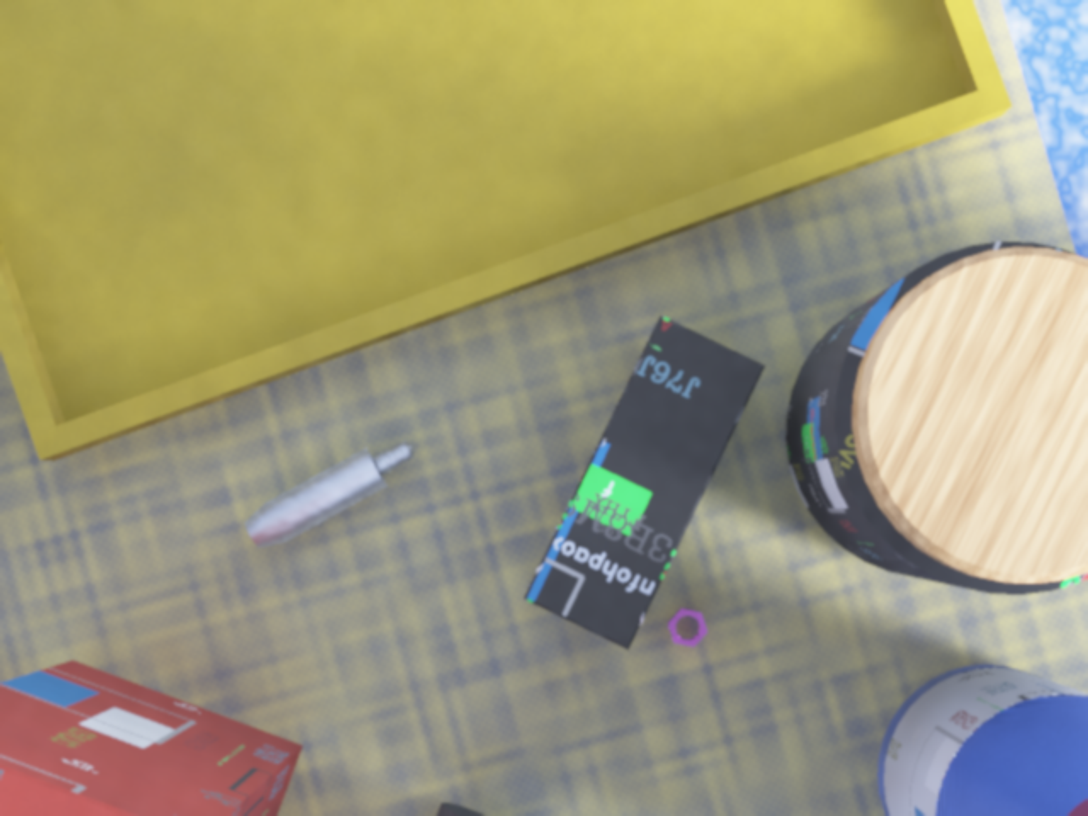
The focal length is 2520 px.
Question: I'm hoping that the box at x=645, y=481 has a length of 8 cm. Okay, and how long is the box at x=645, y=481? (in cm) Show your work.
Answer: Depth ~ 62.6 cm
Edge pixels: (576, 623), (712, 341)
Apparent size = sqrt((712 - 576)**2 + (623 - 341)**2) = 313 px
Real size = depth * apparent size / focal length = 62.6 * 313 / 2520 = 7.8 cm
